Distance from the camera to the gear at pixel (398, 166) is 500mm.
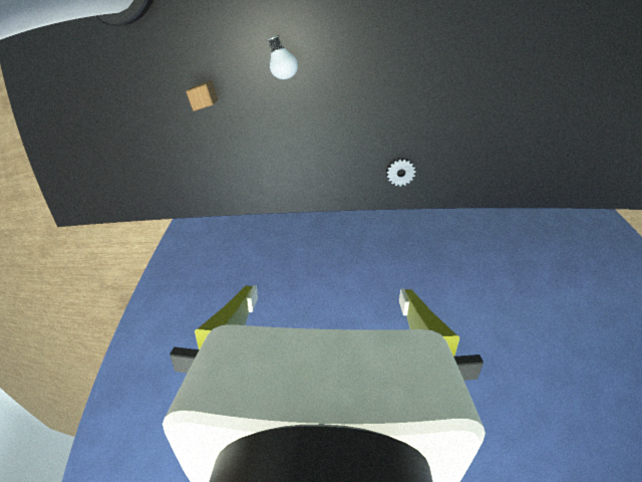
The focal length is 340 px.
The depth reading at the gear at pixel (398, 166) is 500mm.
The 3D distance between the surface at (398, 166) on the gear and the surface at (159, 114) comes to 376mm.
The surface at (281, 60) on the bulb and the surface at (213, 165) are 203mm apart.
